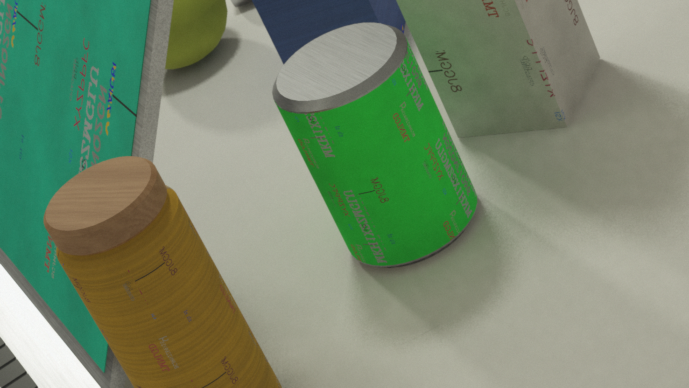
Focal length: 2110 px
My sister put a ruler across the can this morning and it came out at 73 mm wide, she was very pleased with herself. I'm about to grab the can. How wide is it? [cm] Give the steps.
True span ≈ 7.3 cm (given)
There's nothing to calculate: the width is 7.3 cm.
